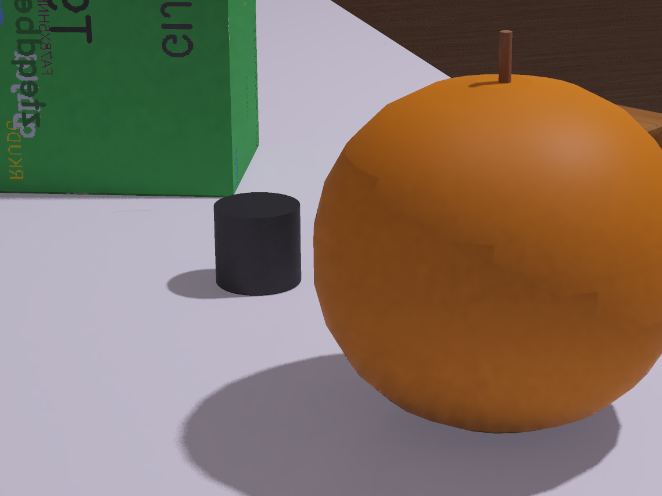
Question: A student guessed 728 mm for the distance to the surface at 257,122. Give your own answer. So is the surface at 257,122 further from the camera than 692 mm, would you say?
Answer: nope

